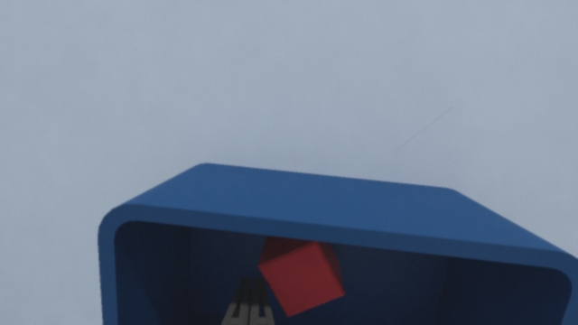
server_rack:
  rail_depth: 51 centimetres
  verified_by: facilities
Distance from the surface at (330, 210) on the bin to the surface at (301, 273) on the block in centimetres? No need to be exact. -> 4 centimetres.
